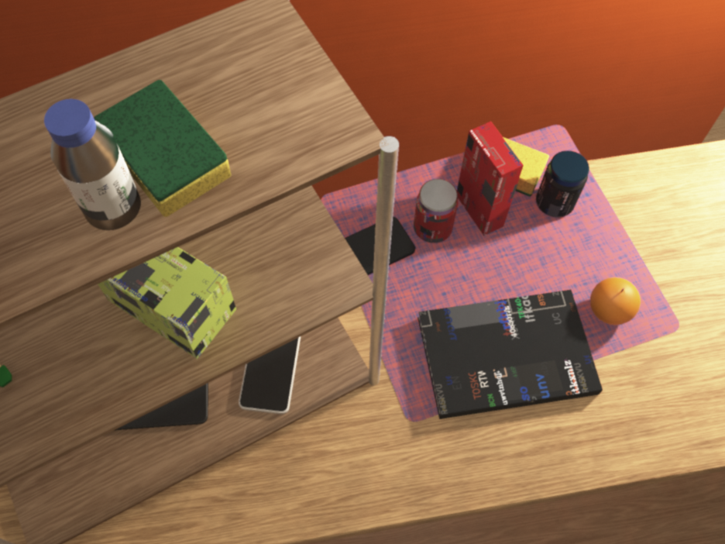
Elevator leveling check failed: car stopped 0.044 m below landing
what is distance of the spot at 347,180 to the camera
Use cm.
183.4 centimeters
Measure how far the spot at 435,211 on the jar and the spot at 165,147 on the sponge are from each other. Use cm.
61.7 centimeters
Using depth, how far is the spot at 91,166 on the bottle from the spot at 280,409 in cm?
63.8 centimeters
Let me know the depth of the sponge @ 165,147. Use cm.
60.8 centimeters
